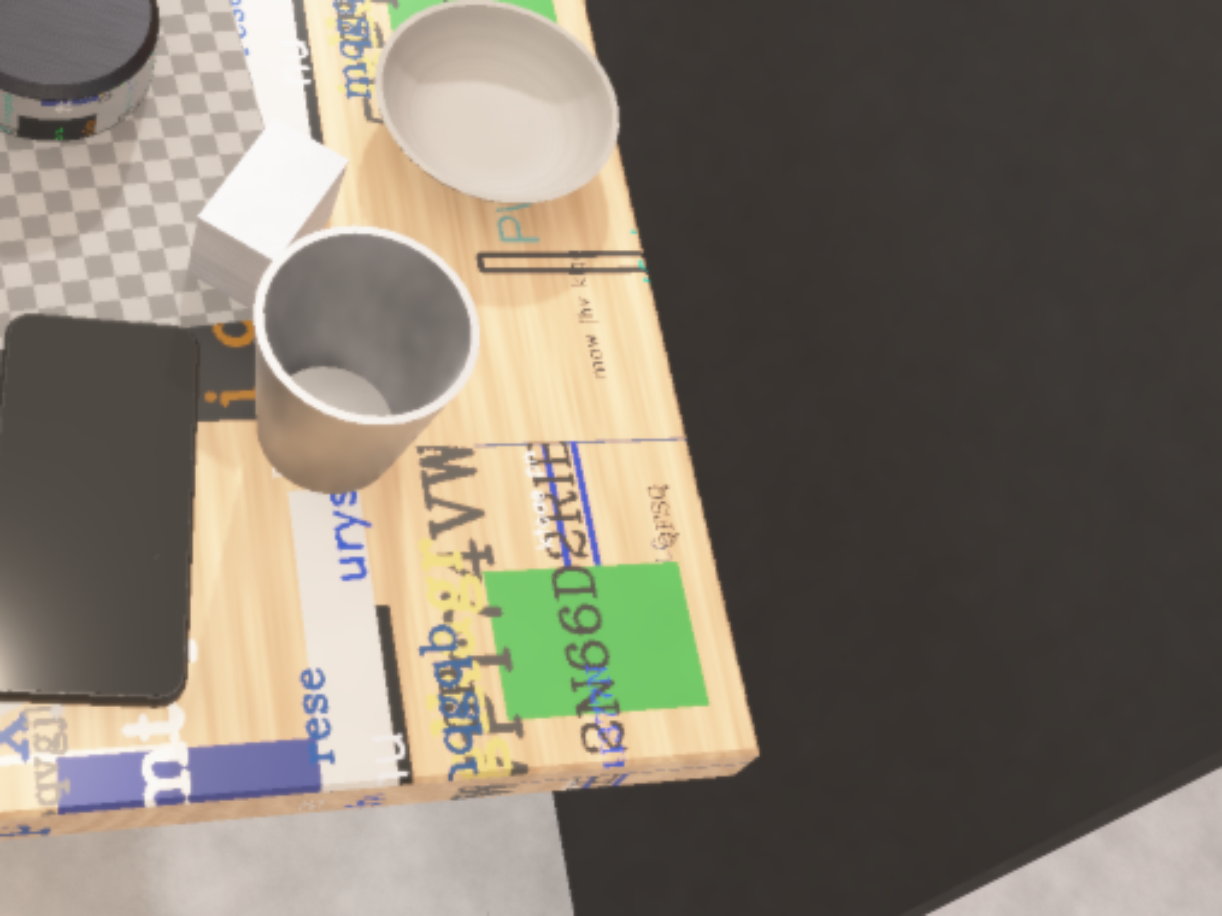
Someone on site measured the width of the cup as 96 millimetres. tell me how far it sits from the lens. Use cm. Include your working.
Actual size ≈ 9.6 cm (from the question)
Endpoints: (257, 361), (477, 357)
Apparent size = sqrt((477 - 257)^2 + (361 - 357)^2) = 220 px
Focal length ≈ 1800 px
Depth = focal length * actual size / apparent size = 1800 * 9.6 / 220 = 78.5 cm
